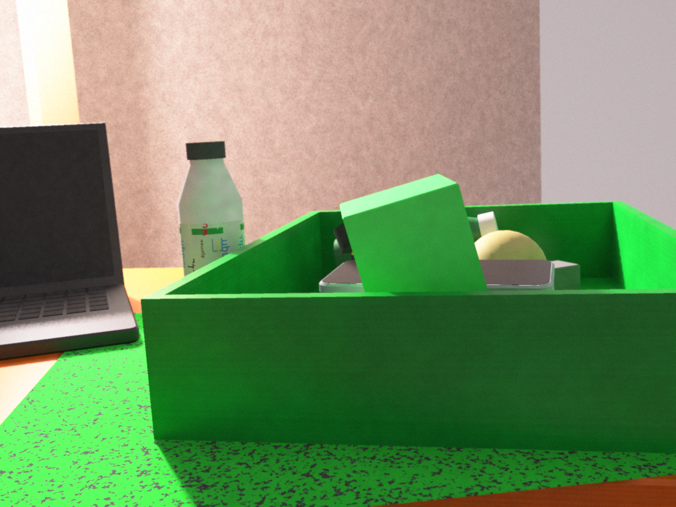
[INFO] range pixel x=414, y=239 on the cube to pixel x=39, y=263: 0.497 meters.
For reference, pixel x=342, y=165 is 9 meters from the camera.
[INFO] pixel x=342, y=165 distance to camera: 9 meters.
